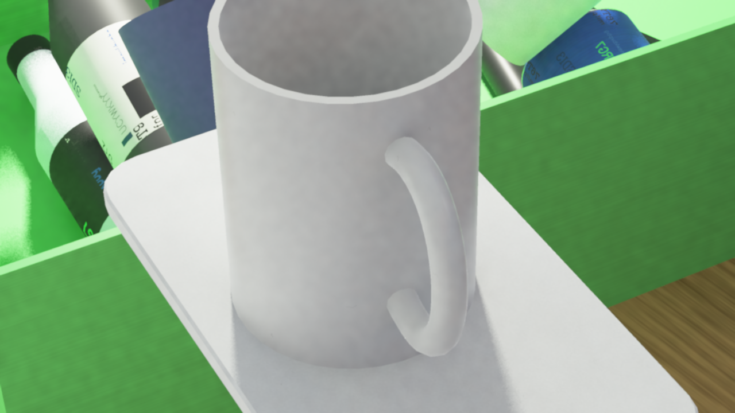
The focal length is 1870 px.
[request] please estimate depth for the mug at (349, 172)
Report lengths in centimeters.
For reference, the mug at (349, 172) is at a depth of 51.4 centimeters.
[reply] 51.4 centimeters
